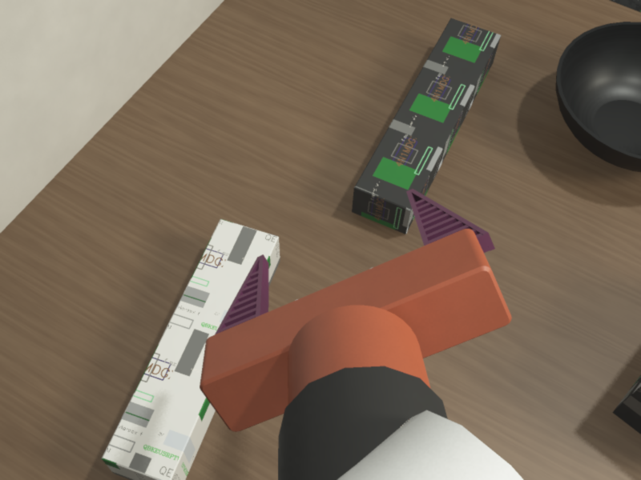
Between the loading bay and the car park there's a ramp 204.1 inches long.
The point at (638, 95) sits 26.6 inches from the camera.
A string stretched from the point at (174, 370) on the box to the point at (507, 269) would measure 10.3 inches.
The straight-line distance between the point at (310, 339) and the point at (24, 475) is 12.6 inches.
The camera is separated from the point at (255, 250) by 21.7 inches.
